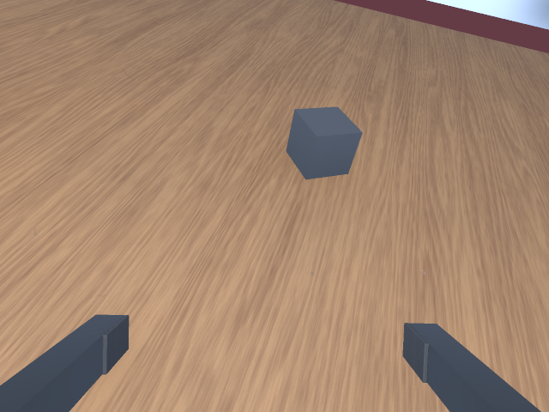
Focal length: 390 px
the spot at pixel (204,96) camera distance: 0.259 metres
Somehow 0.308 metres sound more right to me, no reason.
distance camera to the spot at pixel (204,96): 0.259 metres
